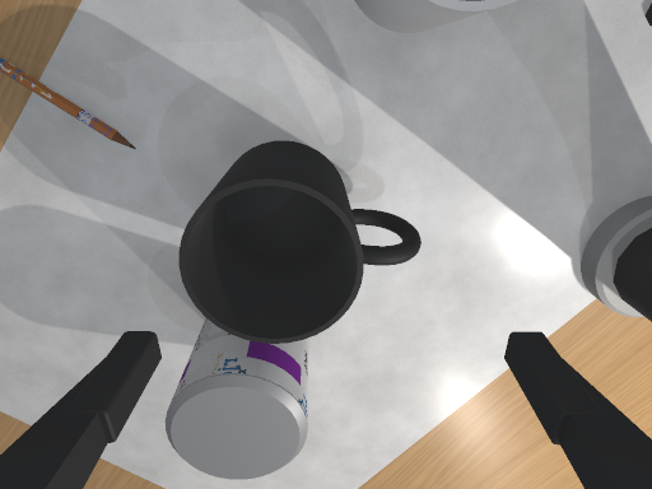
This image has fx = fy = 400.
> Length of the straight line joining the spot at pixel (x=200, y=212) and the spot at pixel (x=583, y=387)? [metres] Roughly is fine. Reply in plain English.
approx 0.15 metres
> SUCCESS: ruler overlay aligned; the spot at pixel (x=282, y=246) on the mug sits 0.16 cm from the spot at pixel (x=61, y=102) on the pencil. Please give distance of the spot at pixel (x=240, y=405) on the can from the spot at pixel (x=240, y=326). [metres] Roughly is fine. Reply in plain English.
roughly 0.04 metres
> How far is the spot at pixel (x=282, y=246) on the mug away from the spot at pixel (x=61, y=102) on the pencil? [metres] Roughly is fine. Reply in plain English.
That 0.16 cm doesn't fit this picture. I'd estimate 0.16 metres.
